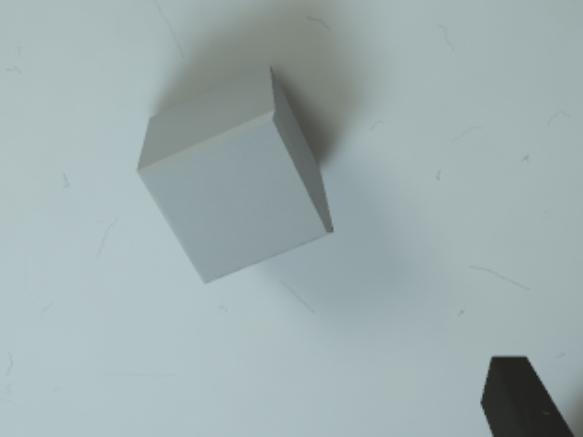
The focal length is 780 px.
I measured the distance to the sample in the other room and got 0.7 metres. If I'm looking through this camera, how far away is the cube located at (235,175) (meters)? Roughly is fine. About 0.16 metres from the camera.
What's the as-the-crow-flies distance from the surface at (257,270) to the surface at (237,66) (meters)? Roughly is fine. It's about 0.06 metres.
